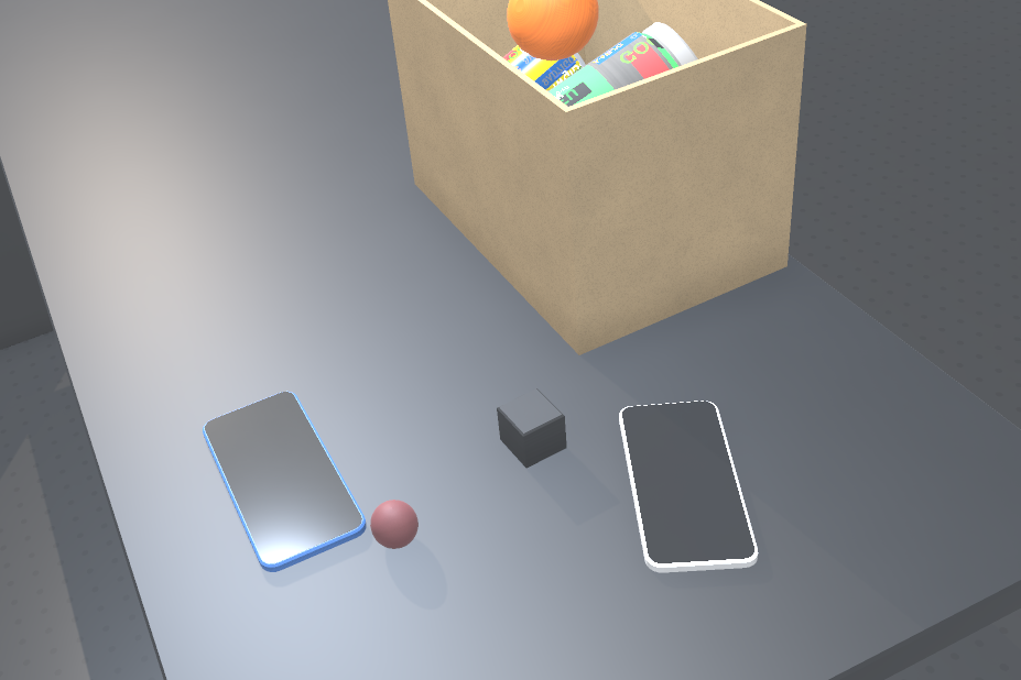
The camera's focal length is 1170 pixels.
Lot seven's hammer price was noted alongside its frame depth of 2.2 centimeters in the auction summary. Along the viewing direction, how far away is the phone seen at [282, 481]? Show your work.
Actual span ≈ 7.7 cm
Edge pixels: (233, 500), (331, 458)
Span in the image = √((331 - 233)² + (500 - 458)²) = 107 px
Depth = focal length · actual span / span in the image = 1170 · 7.7 / 107 = 84.2 cm
